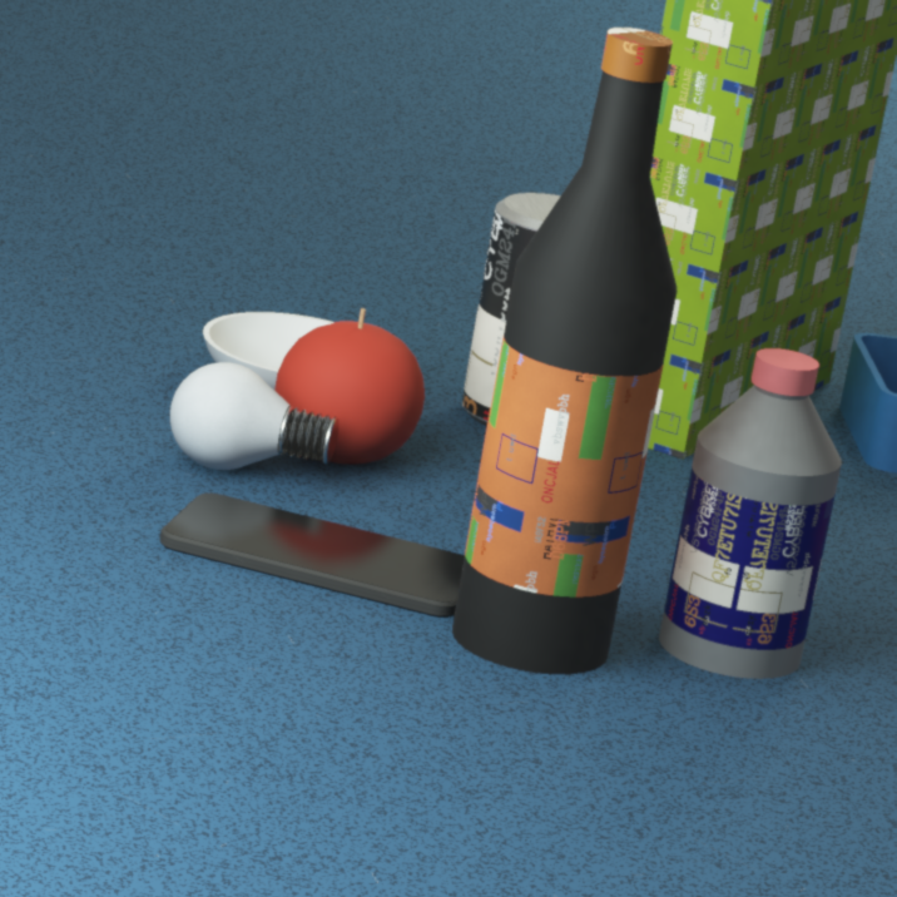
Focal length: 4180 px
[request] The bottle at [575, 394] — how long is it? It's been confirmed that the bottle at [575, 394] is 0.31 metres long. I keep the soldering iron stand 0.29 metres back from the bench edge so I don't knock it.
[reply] 0.31 metres
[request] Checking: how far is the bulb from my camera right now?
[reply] 2.17 metres
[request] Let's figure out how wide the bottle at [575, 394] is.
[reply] 0.08 metres
